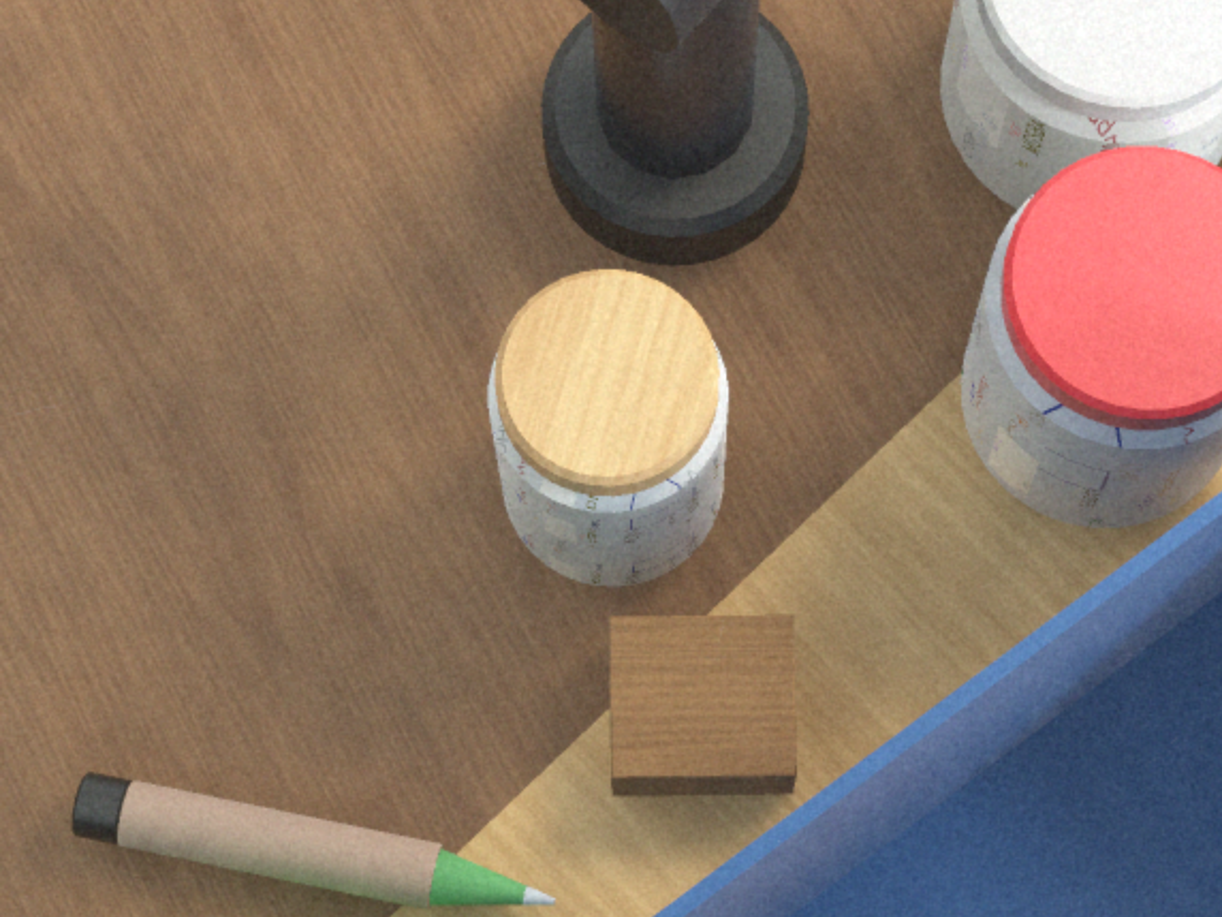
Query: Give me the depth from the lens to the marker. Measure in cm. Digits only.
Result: 101.6
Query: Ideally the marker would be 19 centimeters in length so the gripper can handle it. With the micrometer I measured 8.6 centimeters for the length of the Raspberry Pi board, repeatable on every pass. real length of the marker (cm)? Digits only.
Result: 13.4
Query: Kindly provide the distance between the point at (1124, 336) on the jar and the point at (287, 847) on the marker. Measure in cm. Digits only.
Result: 26.7
